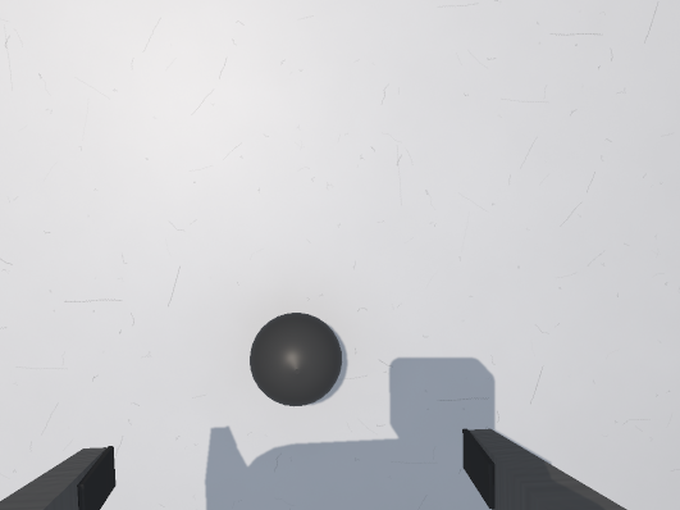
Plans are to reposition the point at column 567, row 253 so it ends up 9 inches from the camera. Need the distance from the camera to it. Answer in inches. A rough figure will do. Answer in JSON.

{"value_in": 12}

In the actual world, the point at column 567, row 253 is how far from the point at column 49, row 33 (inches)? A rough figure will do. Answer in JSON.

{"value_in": 10}

